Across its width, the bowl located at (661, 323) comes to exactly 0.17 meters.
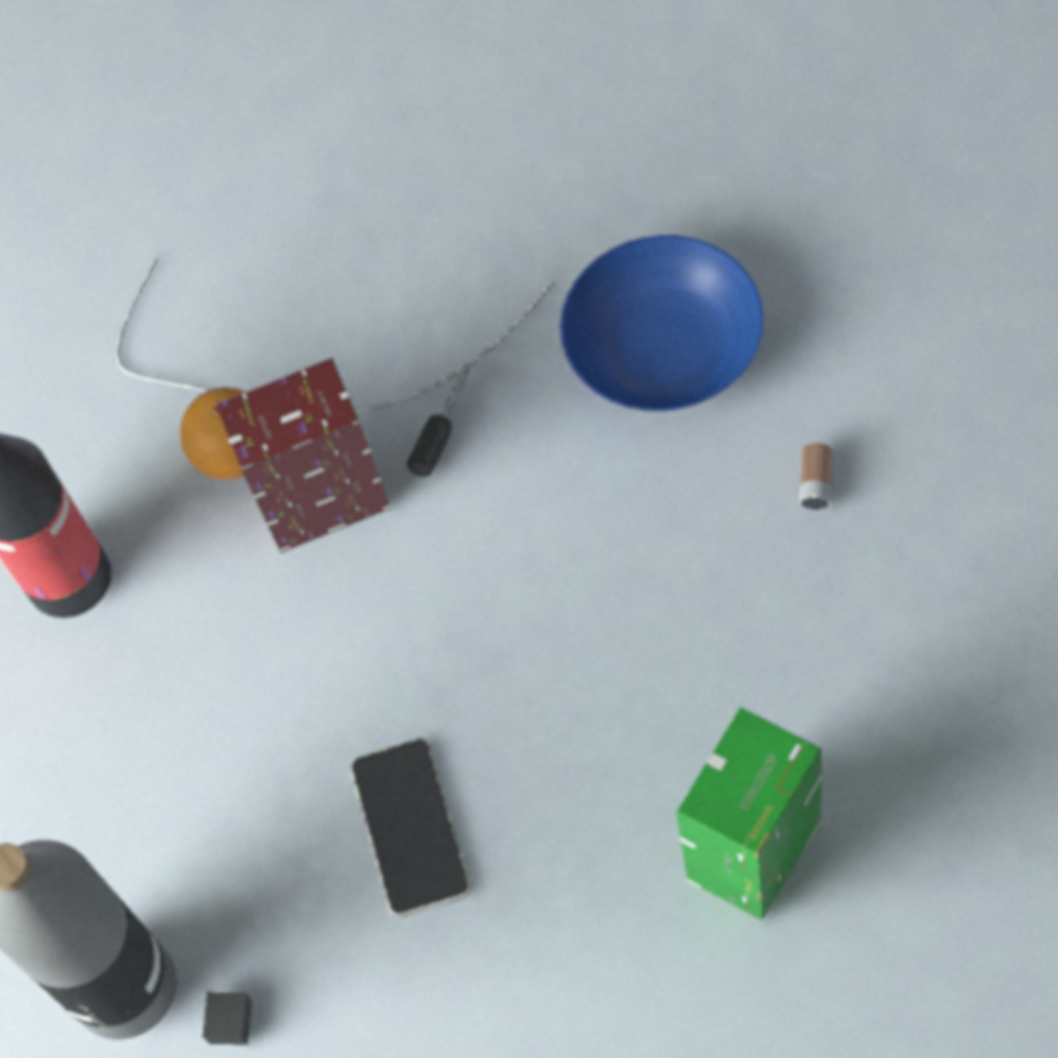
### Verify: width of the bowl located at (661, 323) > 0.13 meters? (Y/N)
Y

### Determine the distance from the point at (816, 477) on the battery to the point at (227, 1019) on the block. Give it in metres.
0.64

